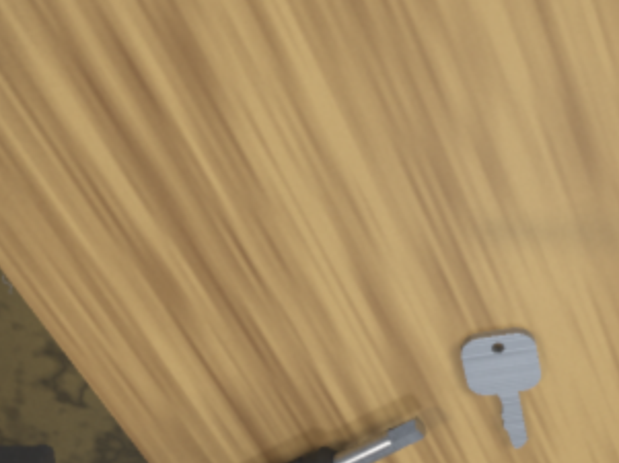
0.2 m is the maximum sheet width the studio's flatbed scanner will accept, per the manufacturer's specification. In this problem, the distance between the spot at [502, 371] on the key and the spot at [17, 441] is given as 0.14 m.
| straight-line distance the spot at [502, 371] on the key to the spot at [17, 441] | 0.14 m |
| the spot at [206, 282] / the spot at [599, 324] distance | 0.099 m |
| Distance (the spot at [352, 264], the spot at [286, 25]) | 0.062 m |
